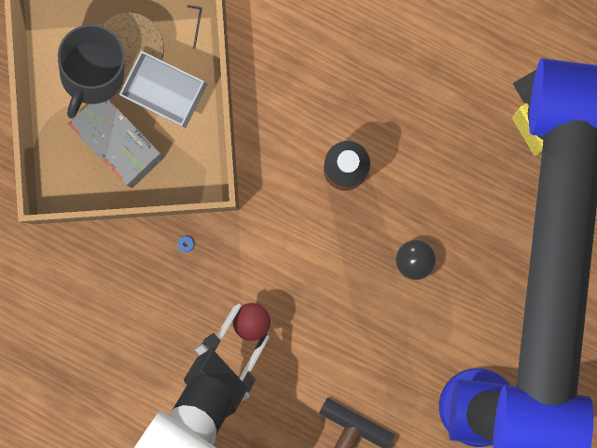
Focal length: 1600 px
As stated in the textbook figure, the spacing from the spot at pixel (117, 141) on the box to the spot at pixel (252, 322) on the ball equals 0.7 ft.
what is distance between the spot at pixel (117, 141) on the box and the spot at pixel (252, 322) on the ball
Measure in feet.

0.7

